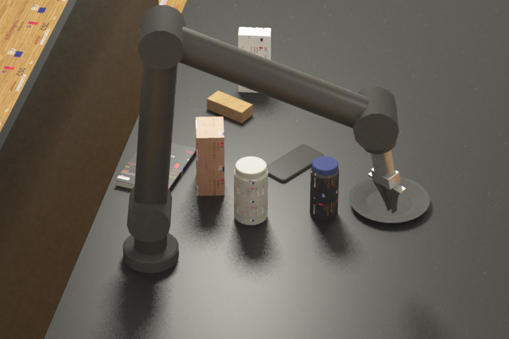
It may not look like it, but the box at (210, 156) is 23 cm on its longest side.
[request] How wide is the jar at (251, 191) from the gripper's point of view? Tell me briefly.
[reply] 9 cm
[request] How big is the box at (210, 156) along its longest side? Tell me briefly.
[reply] Using the given value, 23 cm.
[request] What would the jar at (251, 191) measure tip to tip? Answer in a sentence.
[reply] It's 20 cm long.
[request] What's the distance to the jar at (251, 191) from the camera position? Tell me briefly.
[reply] 577 cm.
